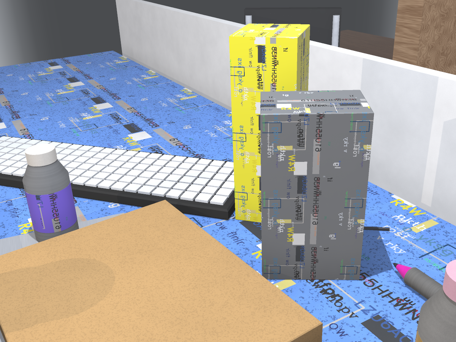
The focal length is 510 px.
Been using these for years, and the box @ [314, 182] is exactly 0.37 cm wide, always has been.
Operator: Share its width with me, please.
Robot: Roughly 9.1 cm. The 0.37 cm figure must have the wrong number or unit.
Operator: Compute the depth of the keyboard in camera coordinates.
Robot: The depth is 66.2 cm.
